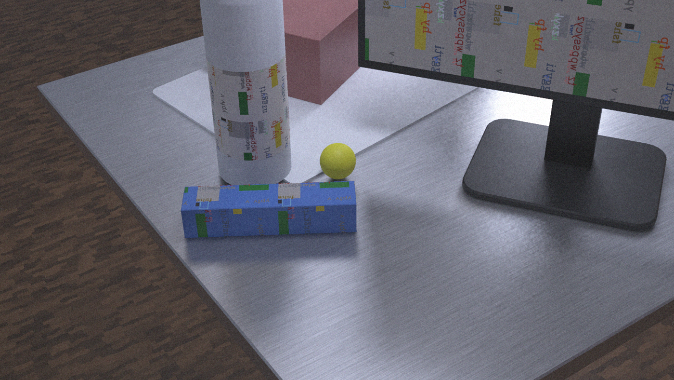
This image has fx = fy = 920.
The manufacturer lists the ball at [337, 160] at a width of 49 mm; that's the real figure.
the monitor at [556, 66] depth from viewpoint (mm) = 1204
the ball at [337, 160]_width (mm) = 49
